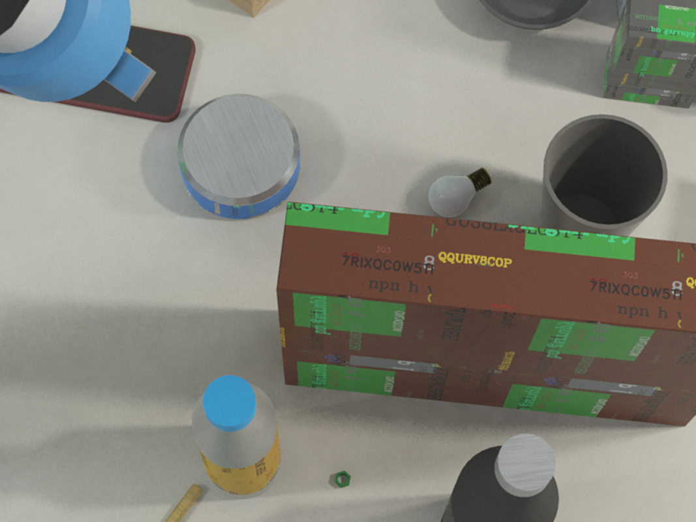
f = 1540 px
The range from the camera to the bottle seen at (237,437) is 89.4 centimetres.
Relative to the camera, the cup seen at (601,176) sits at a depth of 106.4 centimetres.
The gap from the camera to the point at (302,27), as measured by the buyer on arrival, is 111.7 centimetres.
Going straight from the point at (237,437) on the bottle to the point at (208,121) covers 26.5 centimetres.
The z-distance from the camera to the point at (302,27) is 111.7 centimetres.
